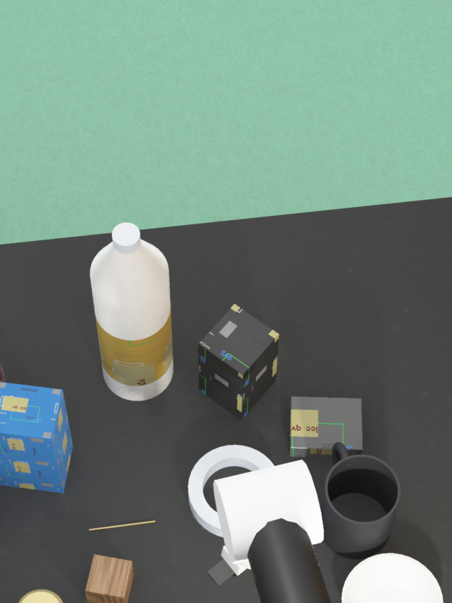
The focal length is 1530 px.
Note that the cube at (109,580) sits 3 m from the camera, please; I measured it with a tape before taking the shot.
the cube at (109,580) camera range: 3 m
